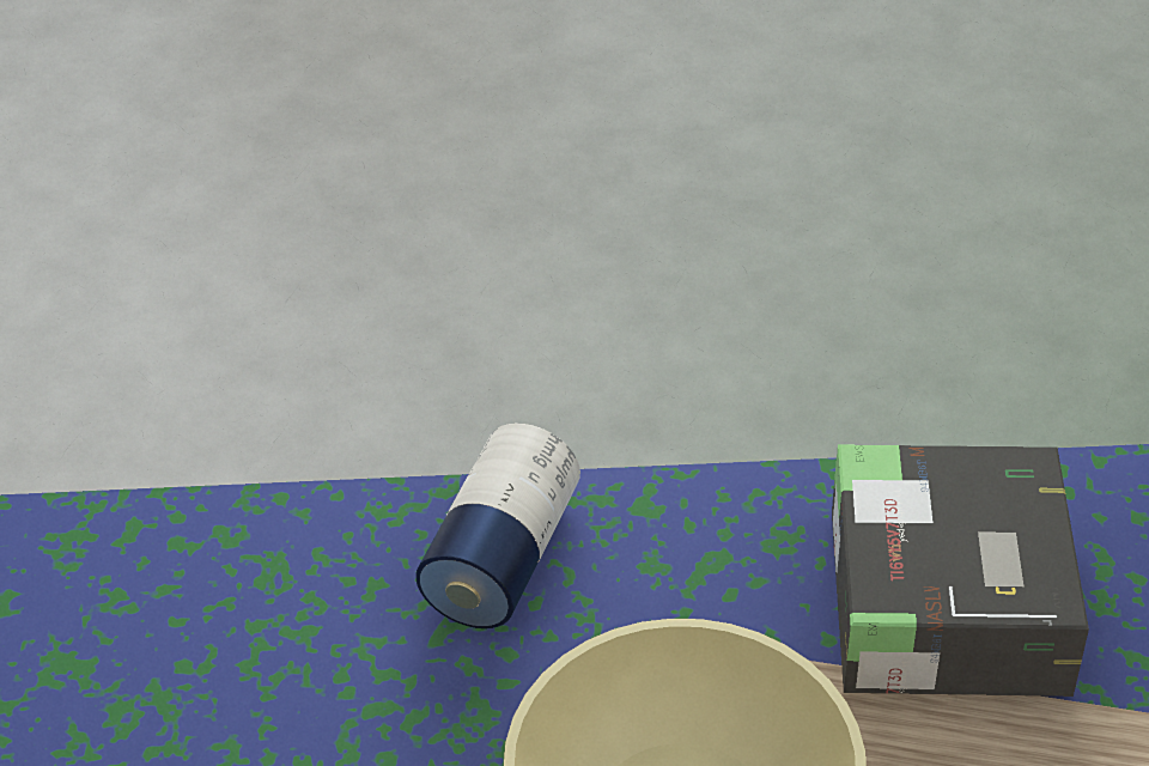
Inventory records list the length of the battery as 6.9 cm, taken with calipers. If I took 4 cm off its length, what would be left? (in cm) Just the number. 2.9
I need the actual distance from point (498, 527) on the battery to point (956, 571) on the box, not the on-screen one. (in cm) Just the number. 14.2
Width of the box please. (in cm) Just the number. 7.3
